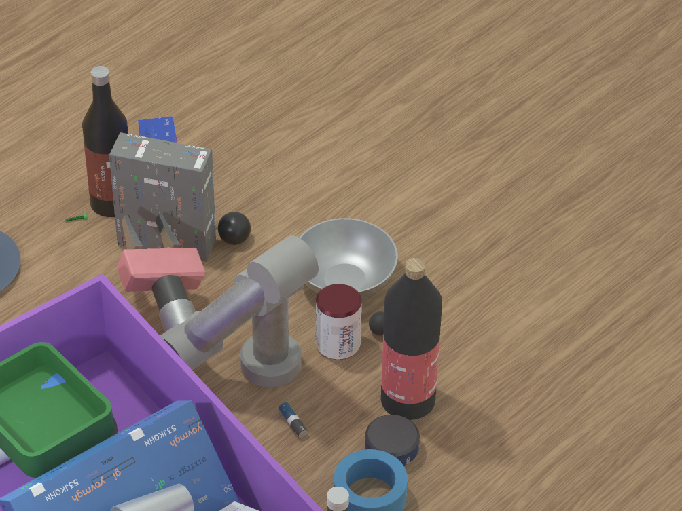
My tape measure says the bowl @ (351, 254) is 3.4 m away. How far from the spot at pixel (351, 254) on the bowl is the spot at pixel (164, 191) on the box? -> 0.32 m
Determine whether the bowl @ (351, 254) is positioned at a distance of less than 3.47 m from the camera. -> yes
